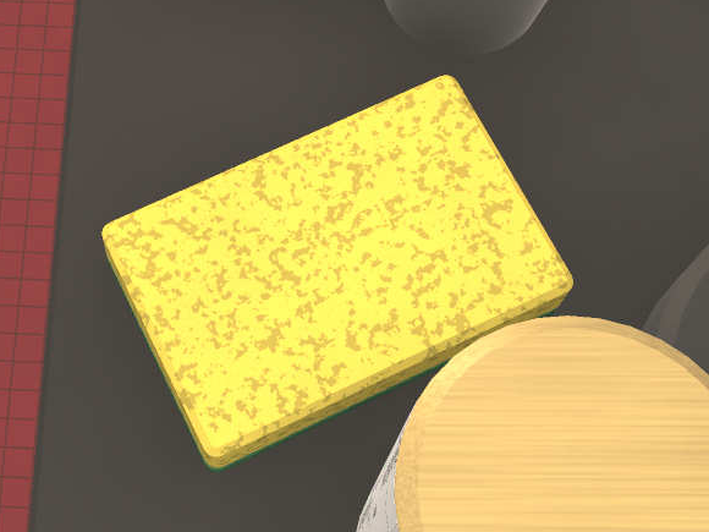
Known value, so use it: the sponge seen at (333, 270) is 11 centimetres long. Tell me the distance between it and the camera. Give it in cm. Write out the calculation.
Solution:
Actual size = 11.0 cm, as given
Edges: (151, 354), (514, 181)
Apparent size = sqrt((514 - 151)**2 + (354 - 181)**2) = 402 px
Focal length ~ 1490 px
Depth = focal length * actual size / apparent size = 1490 * 11.0 / 402 = 40.8 cm
